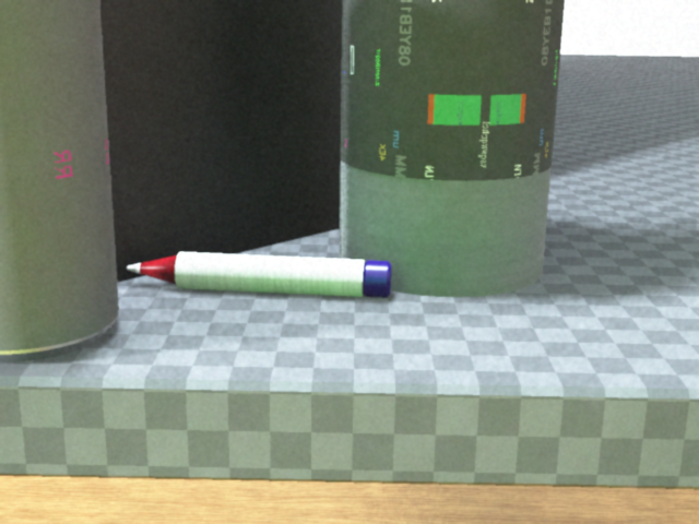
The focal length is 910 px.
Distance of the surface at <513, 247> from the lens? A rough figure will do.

about 0.31 m

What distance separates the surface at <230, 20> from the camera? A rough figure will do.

about 0.33 m

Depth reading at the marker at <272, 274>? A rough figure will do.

about 0.3 m

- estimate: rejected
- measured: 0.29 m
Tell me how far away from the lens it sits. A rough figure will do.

0.29 m

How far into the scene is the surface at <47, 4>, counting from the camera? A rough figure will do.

about 0.22 m

